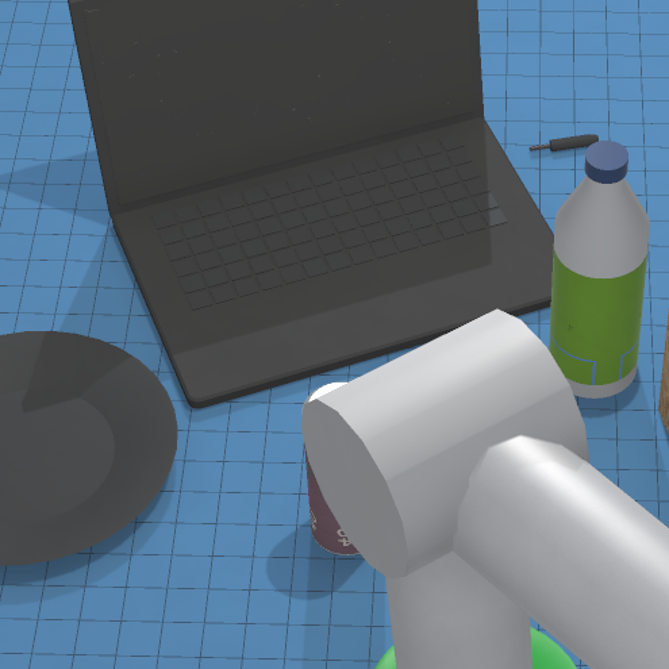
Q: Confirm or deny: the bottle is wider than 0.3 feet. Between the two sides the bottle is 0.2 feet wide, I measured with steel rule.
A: no
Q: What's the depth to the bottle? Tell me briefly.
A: Depth: 4.9 feet.
